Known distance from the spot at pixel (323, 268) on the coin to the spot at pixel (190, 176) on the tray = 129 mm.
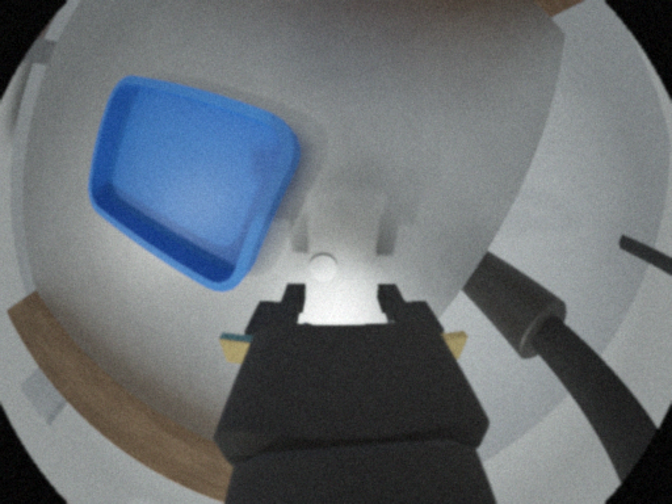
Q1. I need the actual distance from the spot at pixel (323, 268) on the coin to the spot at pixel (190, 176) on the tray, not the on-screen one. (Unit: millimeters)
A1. 129 mm

